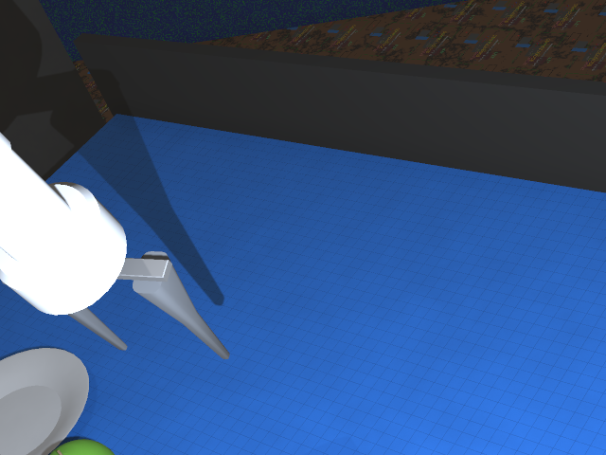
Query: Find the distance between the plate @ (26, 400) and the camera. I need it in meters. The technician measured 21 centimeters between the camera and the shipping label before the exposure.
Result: 1.196
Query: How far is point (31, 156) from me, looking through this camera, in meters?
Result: 1.607
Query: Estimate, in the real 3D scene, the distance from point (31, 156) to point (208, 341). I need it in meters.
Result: 0.975
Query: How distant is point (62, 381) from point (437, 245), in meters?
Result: 0.421
